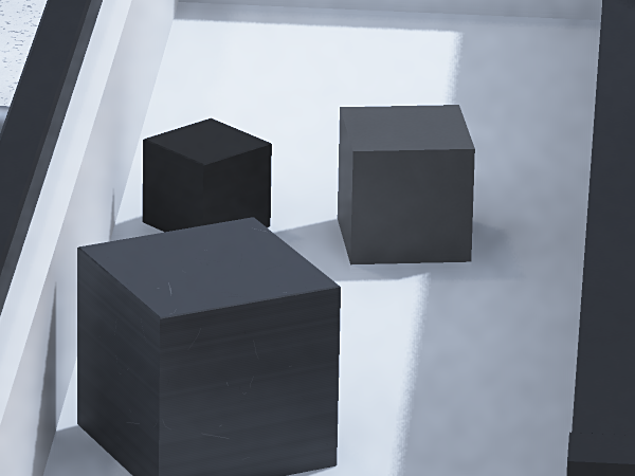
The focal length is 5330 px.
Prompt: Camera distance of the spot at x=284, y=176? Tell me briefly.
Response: Roughly 1.51 m.

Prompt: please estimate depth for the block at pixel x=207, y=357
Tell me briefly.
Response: 1.3 m, roughly.

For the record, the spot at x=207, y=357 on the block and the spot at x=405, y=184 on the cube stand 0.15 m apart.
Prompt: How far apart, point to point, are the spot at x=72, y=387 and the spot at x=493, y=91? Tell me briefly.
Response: Straight line: 0.24 m.

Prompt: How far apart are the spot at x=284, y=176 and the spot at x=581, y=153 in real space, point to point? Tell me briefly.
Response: I get 0.08 m.

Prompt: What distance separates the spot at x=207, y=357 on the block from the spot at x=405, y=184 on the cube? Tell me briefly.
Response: It comes to 0.15 m.

